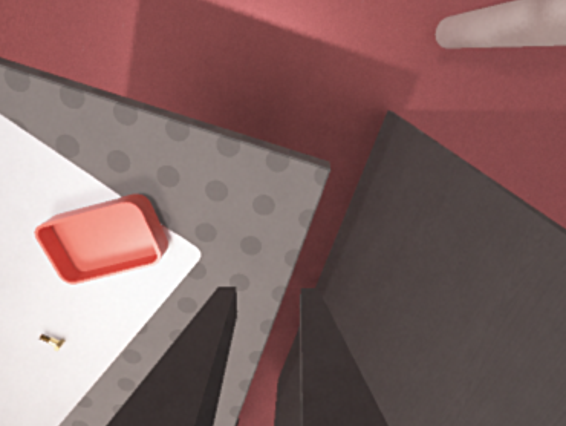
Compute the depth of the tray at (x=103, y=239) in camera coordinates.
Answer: 399 millimeters
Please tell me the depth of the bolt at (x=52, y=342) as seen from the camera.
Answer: 458 millimeters
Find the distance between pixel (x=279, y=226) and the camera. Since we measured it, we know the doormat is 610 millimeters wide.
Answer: 383 millimeters
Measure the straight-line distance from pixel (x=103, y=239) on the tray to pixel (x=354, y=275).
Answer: 750 millimeters
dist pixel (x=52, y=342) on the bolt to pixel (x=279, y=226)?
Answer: 320 millimeters
